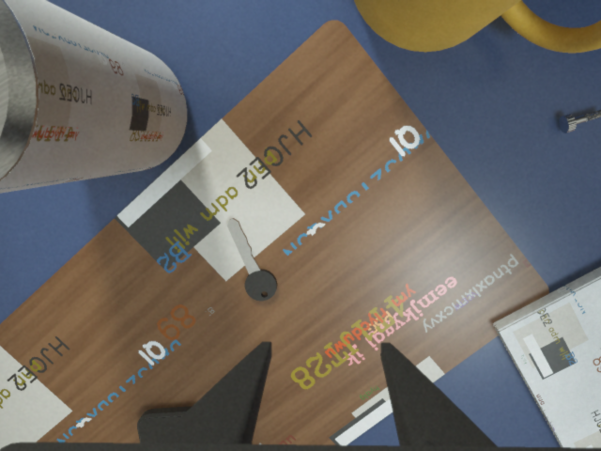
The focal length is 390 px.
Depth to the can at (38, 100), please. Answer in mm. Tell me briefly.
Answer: 109mm.
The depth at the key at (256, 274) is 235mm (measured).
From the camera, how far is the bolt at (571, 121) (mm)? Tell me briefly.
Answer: Depth: 200mm.
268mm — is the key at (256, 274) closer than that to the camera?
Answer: Yes
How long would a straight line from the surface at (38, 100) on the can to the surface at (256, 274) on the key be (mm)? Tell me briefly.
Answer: It comes to 147mm.
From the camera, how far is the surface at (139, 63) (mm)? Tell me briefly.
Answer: It's 172mm away.
